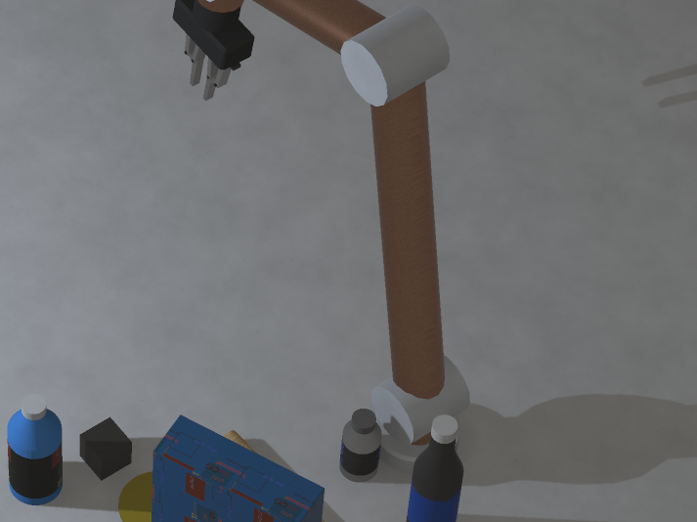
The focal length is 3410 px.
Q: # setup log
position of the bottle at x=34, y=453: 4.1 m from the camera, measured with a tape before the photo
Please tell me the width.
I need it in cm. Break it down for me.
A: Distance from the camera ≈ 410.0 cm (as stated)
Opposite edges: (7, 450), (61, 448)
Span in the image = √((61 − 7)² + (450 − 448)²) = 54 px
True span = distance from the camera × span in the image ÷ focal length = 410.0 × 54 ÷ 3410 = 6.5 cm
